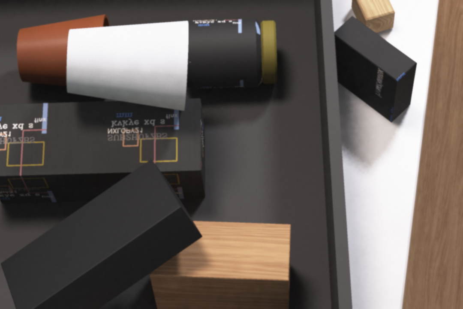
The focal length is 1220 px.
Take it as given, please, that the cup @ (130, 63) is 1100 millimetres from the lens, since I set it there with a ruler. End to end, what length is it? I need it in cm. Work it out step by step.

Depth: about 110.0 cm (given)
Opposite edges: (66, 62), (187, 65)
Apparent span = sqrt((187 - 66)^2 + (65 - 62)^2) = 121 px
True span = depth * apparent span / focal length = 110.0 * 121 / 1220 = 10.9 cm
